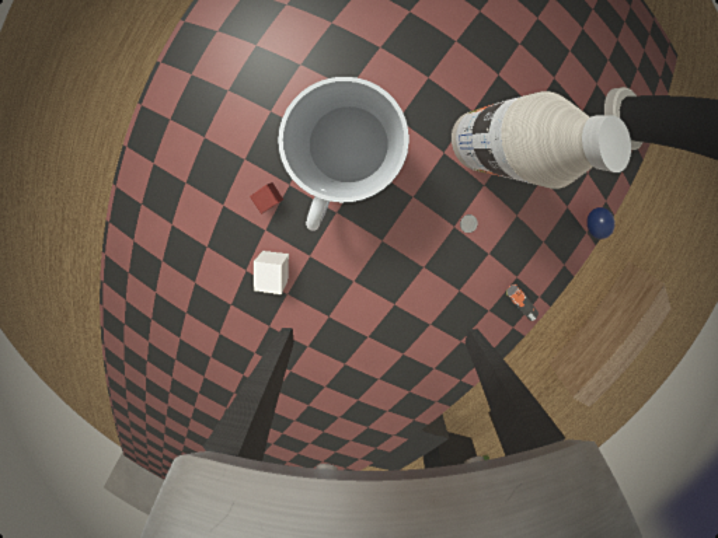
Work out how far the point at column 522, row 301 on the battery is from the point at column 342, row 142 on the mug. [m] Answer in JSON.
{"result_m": 0.29}
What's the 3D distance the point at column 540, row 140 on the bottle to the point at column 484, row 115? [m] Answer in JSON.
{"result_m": 0.075}
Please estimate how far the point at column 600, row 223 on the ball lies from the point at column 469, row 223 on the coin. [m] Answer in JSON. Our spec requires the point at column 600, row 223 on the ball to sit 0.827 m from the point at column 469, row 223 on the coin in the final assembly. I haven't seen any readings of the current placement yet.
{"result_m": 0.186}
